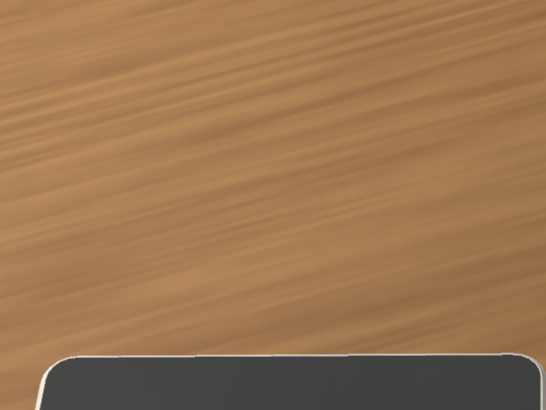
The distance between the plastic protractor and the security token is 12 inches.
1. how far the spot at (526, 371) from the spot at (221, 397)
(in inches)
3.7 inches.
